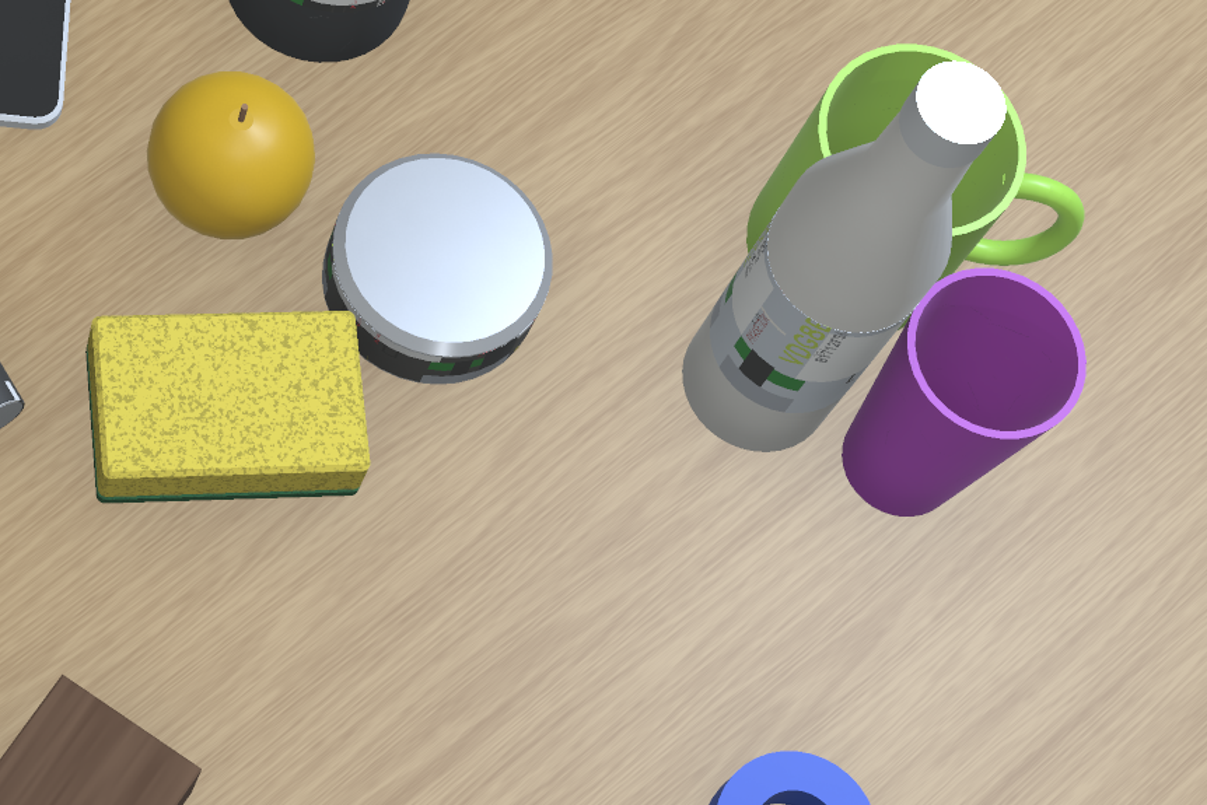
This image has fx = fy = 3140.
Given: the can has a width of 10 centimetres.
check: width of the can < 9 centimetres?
No.
